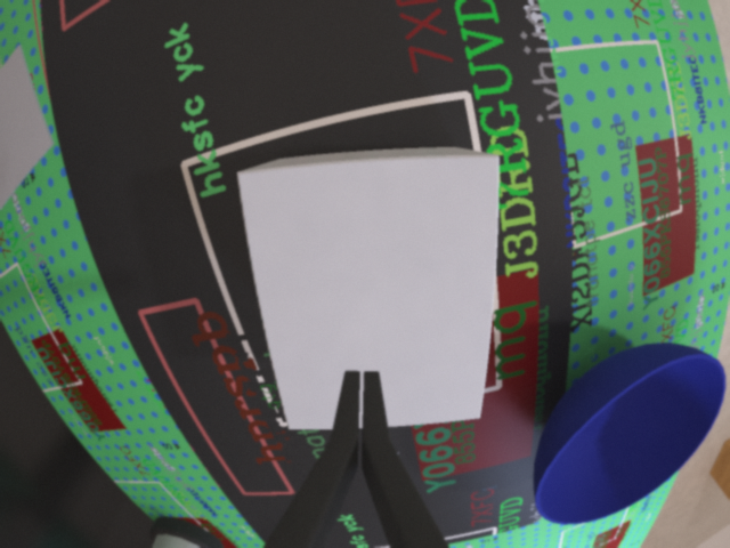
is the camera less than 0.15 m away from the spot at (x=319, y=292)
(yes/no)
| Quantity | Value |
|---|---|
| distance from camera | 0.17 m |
No.

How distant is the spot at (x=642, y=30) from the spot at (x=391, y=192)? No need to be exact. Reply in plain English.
0.26 m

